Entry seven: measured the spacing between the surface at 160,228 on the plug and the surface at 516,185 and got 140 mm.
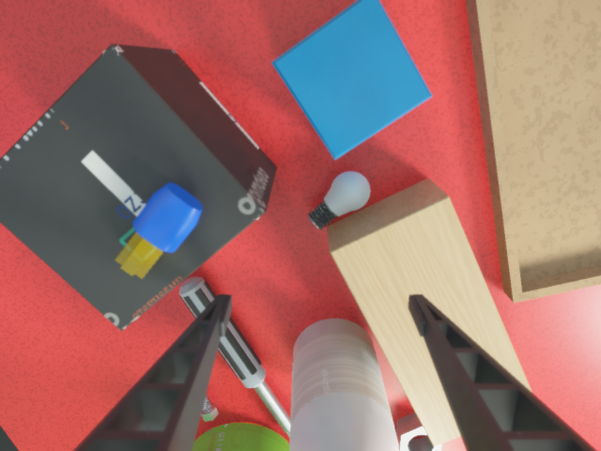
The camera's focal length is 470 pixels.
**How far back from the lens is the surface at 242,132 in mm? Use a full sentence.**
The range from the camera to the surface at 242,132 is 175 mm.

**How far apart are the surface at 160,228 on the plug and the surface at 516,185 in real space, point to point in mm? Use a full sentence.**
The vector from the surface at 160,228 on the plug to the surface at 516,185 has a length of 140 mm.

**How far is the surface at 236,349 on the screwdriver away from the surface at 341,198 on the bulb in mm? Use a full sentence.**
The 3D distance between the surface at 236,349 on the screwdriver and the surface at 341,198 on the bulb comes to 81 mm.

